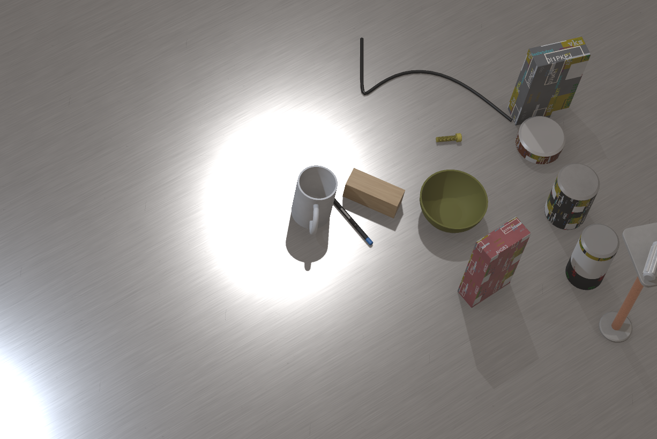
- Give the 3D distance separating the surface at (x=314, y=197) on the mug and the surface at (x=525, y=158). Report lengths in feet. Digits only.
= 1.3
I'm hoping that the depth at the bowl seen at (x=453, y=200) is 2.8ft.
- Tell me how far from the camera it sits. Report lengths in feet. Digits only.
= 11.3
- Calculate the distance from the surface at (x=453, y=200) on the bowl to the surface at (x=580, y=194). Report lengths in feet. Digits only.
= 0.7
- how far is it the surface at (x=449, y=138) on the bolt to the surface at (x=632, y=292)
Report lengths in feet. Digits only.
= 1.5
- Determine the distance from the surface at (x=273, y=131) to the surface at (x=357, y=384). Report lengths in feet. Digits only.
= 1.6
